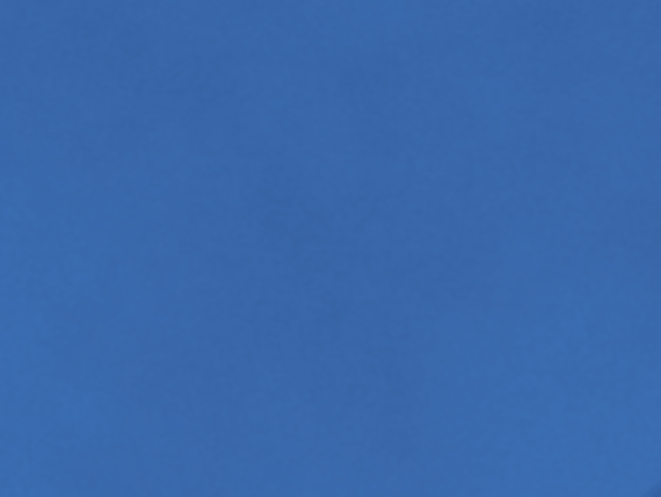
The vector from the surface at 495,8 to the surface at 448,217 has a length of 3 centimeters.
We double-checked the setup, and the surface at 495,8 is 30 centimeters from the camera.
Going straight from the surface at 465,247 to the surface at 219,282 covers 3 centimeters.
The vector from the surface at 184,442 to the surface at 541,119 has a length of 6 centimeters.
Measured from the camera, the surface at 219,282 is 28 centimeters away.
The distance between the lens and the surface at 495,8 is 30 centimeters.
